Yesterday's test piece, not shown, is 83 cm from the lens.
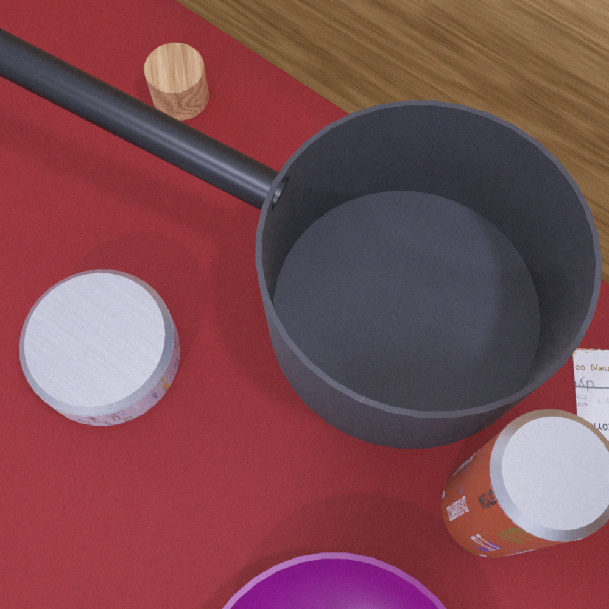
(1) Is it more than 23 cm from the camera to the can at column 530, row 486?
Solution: Yes.
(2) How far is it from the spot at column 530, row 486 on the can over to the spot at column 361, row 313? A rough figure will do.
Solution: I get 18 cm.
